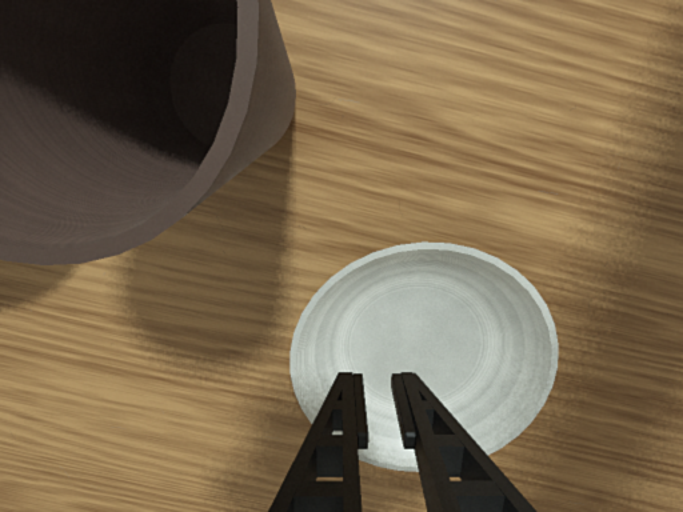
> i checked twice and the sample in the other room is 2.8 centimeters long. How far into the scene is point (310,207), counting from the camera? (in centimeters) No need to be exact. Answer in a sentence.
That's 18 centimeters.
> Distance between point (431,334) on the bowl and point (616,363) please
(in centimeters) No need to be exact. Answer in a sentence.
That's roughly 10 centimeters.
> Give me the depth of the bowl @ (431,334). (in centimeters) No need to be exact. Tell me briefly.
Close to 19 centimeters.
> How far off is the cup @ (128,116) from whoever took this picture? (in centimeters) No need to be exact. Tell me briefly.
Maybe 13 centimeters.
